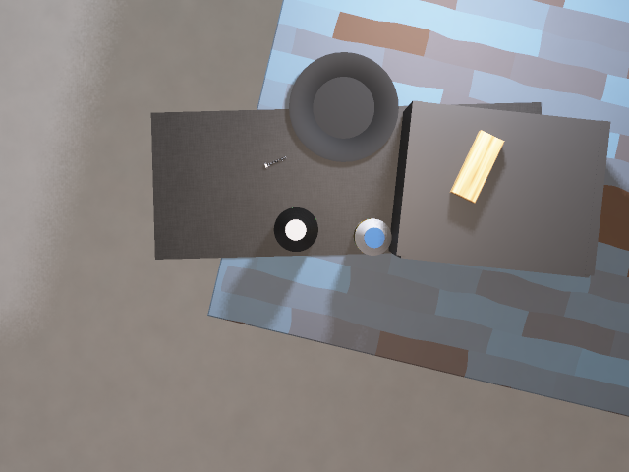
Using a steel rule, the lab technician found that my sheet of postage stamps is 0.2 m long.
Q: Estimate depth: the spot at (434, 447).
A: ~3.37 m
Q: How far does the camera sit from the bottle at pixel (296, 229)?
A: ~2.26 m
